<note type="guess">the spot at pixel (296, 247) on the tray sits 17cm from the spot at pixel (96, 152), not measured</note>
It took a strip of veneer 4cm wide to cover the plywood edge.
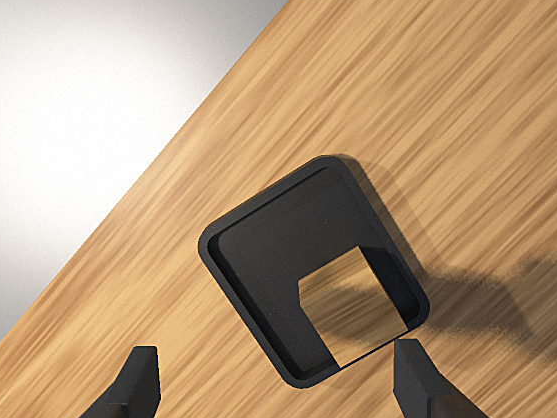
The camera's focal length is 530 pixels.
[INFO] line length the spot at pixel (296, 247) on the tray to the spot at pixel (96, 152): 12cm
